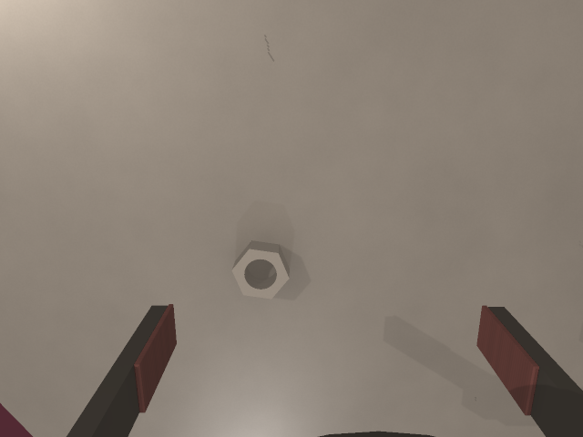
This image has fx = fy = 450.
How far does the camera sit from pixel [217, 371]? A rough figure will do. 0.26 m.
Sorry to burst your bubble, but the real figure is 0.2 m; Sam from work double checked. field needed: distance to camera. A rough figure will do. 0.2 m.
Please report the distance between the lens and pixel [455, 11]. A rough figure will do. 0.16 m.
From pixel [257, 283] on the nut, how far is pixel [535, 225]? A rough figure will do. 0.11 m.
